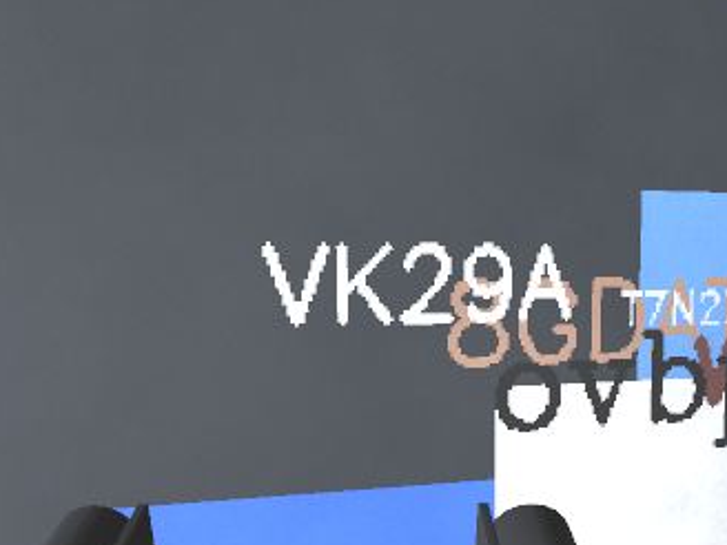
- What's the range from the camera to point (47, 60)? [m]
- ~0.116 m
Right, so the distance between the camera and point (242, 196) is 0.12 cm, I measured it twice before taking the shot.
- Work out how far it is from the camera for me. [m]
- Roughly 0.121 m. The 0.12 cm figure must have the wrong number or unit.
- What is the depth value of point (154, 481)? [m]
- ~0.116 m
